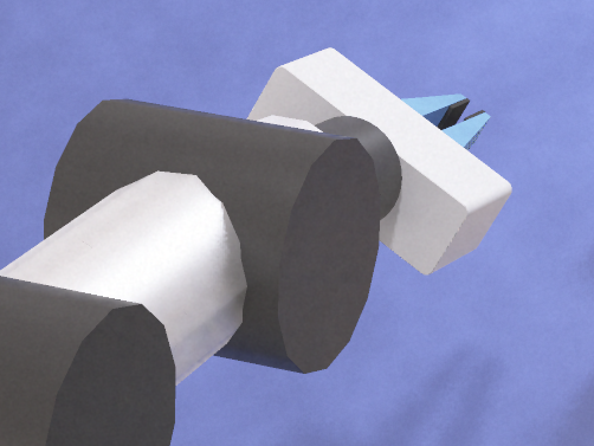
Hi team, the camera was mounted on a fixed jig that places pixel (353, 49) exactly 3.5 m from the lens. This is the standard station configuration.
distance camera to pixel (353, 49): 3.5 m.
